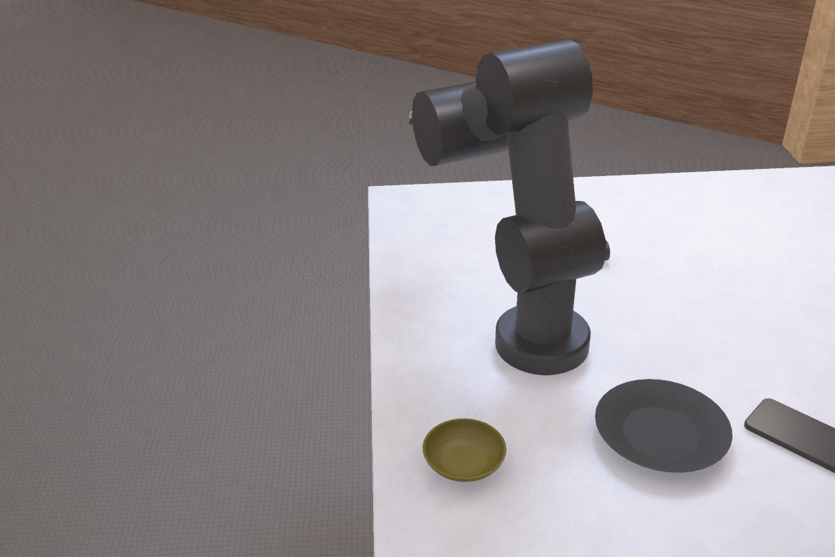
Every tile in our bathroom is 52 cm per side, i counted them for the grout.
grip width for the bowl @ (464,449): 10 cm.
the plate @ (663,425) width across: 17 cm.
